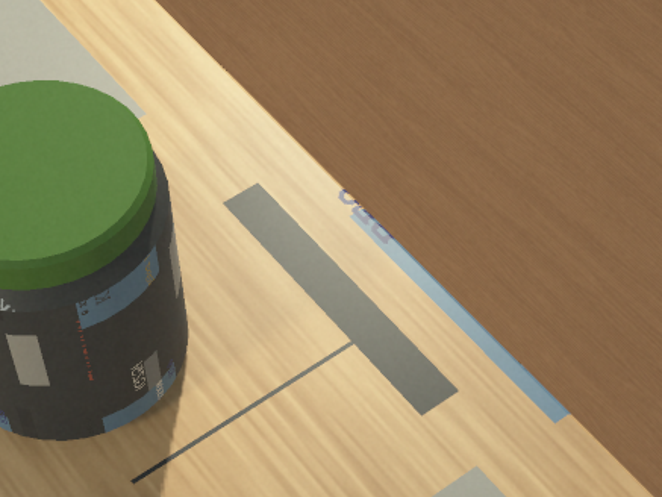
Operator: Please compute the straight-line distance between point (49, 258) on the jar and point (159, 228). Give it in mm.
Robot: 45 millimetres
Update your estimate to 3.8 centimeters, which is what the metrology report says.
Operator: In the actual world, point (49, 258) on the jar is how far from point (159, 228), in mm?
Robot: 38 millimetres
